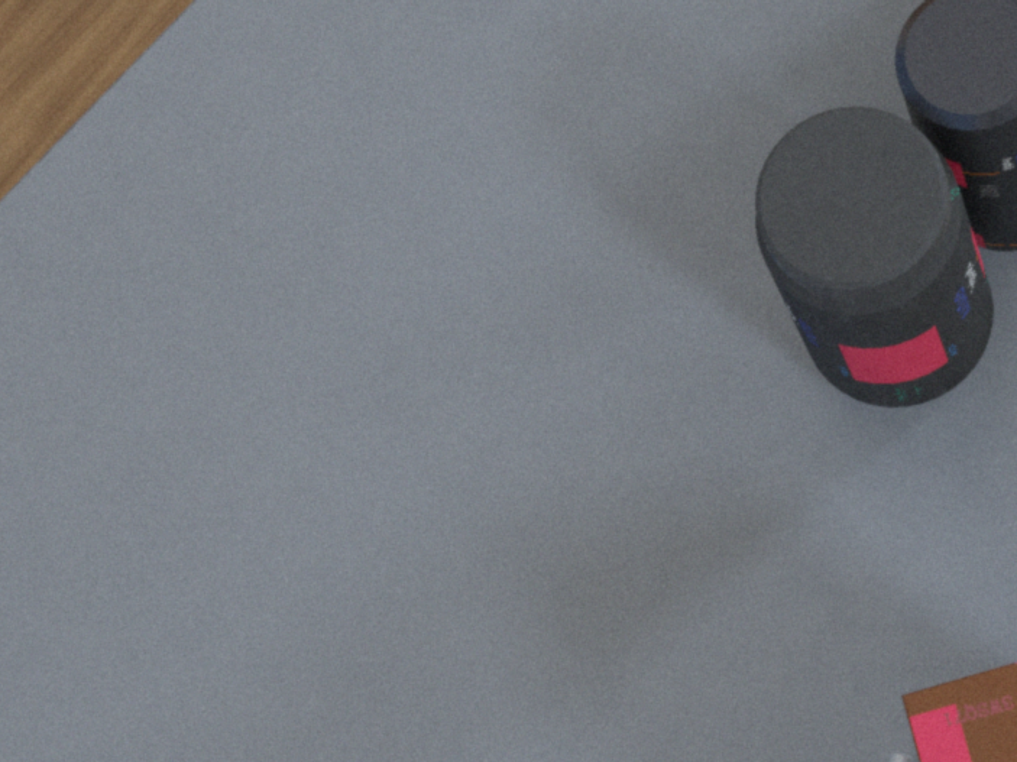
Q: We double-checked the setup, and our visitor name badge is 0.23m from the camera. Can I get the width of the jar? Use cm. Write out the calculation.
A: Distance ≈ 131.8 cm
Opposite edges: (779, 288), (970, 225)
Apparent span = √((970 - 779)² + (288 - 225)²) = 201 px
Focal length ≈ 3900 px
Physical span = distance · apparent span / focal length = 131.8 · 201 / 3900 = 6.8 cm
